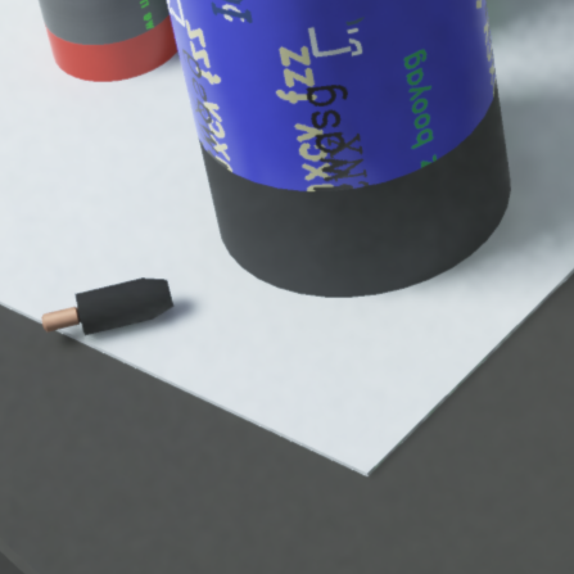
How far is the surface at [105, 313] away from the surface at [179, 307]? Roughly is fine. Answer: about 2 cm
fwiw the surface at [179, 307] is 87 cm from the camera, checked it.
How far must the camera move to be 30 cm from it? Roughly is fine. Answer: 57 cm
